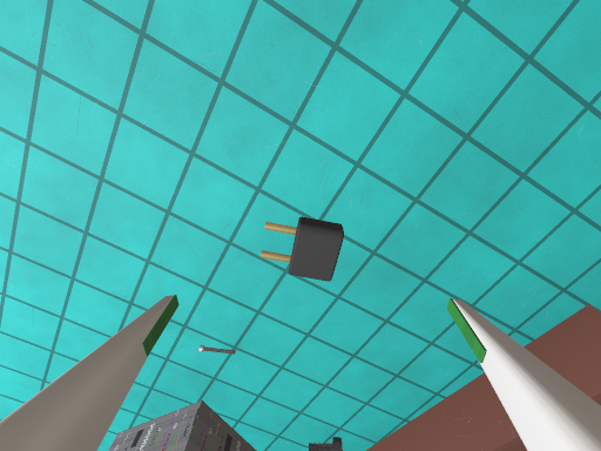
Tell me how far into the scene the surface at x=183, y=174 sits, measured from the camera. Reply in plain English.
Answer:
6in or so.
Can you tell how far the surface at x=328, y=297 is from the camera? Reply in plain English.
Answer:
I'd estimate 8in.
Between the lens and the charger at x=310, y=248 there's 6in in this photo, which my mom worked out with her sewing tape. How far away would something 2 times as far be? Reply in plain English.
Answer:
That comes to 12in.
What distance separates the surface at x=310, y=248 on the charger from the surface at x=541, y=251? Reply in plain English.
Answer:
Straight line: 5in.
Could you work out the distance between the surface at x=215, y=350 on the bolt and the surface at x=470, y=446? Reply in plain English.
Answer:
7in
